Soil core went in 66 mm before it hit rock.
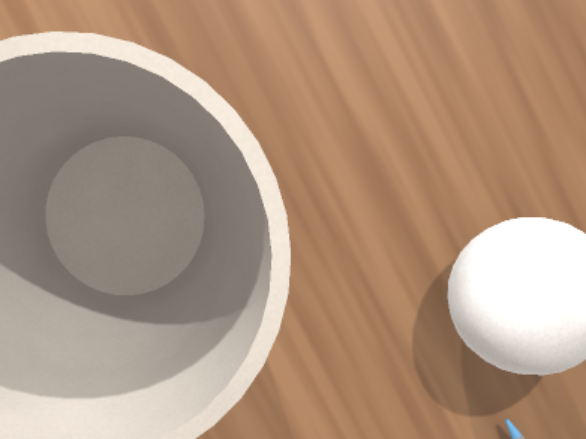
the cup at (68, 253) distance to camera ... 217 mm.
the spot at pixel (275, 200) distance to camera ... 127 mm.
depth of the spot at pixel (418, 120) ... 229 mm.
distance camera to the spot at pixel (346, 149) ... 227 mm.
